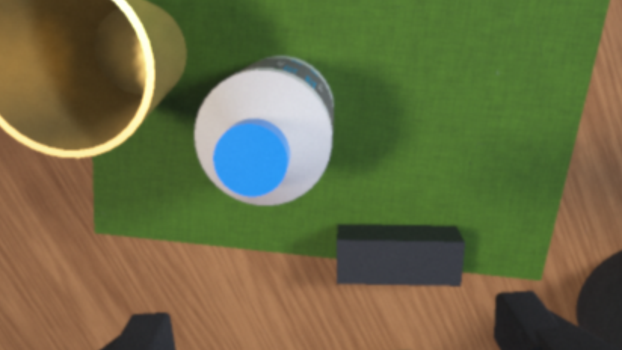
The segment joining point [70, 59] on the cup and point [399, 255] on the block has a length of 217 millimeters.
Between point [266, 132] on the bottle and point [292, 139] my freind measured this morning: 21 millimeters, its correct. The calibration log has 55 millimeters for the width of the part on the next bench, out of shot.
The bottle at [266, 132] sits 229 millimeters from the camera.
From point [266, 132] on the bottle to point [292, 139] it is 21 millimeters.
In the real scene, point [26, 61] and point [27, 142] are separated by 49 millimeters, point to point.
